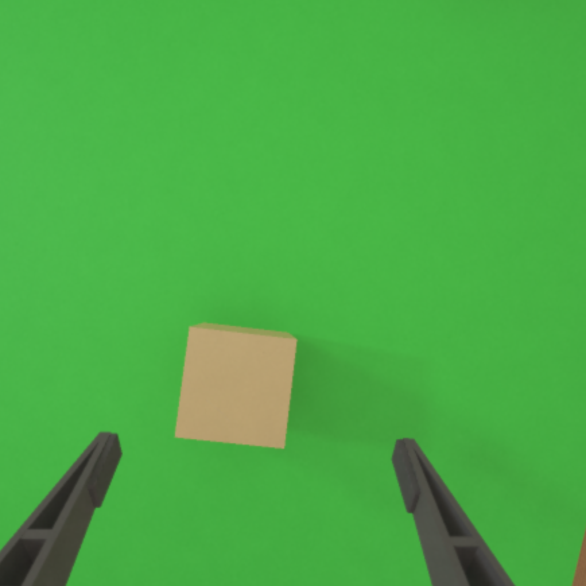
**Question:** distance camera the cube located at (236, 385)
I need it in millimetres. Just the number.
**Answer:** 158

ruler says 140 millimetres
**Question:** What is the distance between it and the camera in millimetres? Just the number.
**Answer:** 140

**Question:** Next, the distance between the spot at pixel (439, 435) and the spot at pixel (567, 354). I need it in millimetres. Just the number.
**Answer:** 75

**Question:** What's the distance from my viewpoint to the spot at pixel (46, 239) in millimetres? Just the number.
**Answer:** 173

